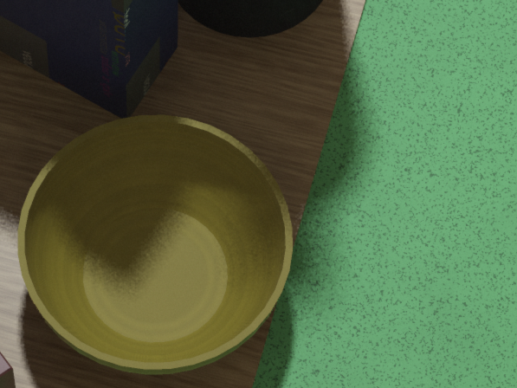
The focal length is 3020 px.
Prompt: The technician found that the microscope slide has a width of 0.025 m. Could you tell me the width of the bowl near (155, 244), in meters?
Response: 0.11 m, roughly.

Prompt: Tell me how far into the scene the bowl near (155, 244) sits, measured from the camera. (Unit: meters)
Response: 1.29 m, roughly.

